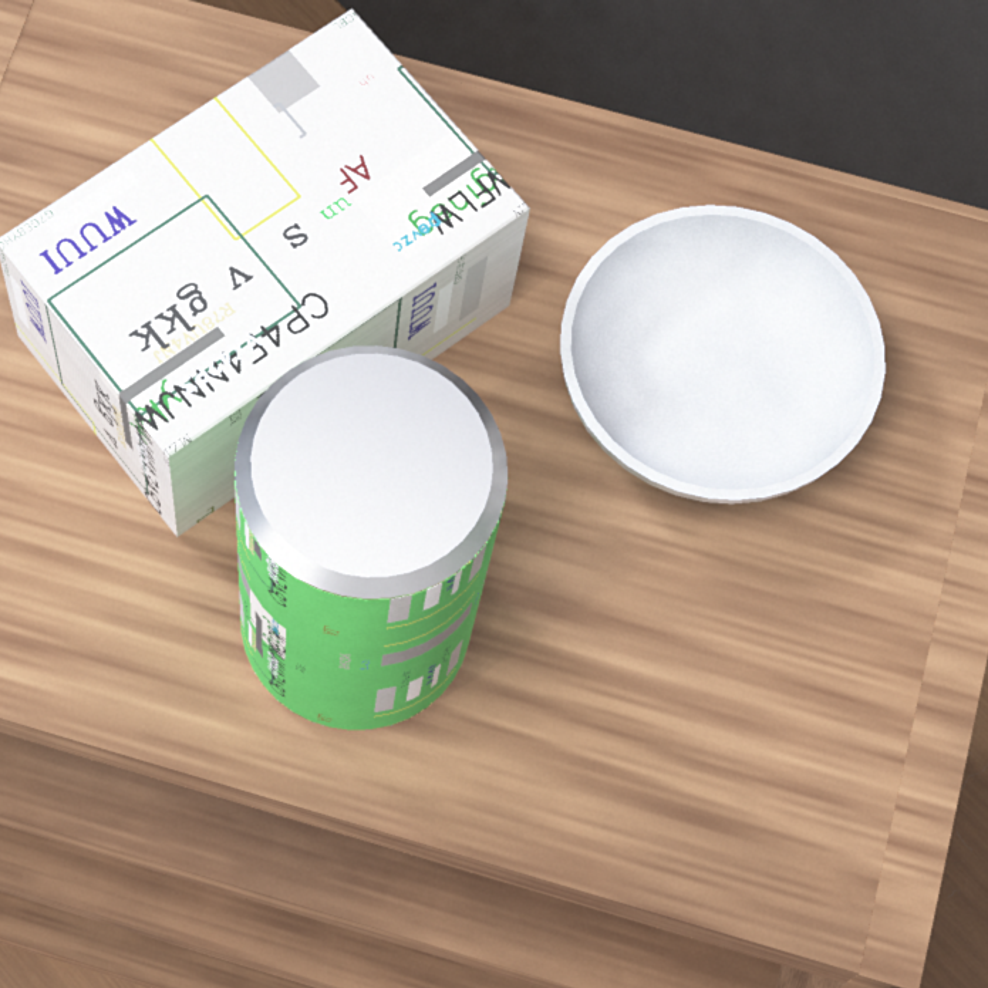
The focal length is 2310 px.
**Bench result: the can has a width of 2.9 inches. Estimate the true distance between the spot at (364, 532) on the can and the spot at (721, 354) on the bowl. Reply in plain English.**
I get 8.9 inches.

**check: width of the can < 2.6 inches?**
no

